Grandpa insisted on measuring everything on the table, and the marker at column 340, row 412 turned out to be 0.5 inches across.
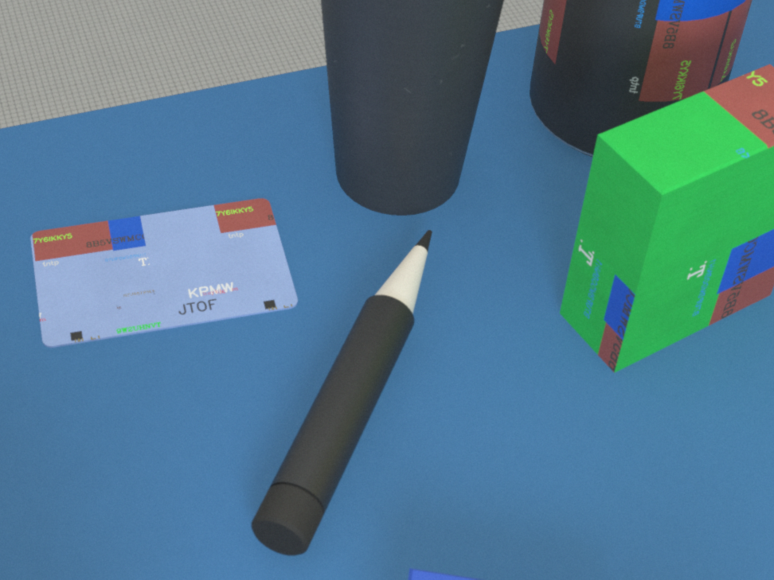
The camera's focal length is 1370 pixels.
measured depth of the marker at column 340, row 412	11.9 inches
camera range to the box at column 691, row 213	11.7 inches
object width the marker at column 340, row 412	0.5 inches
